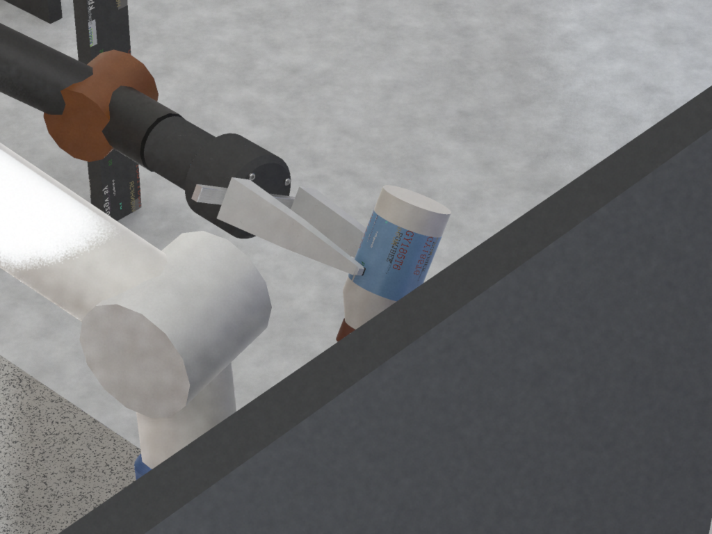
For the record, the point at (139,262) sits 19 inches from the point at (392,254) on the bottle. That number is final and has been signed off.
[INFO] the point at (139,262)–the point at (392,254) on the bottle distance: 19 inches
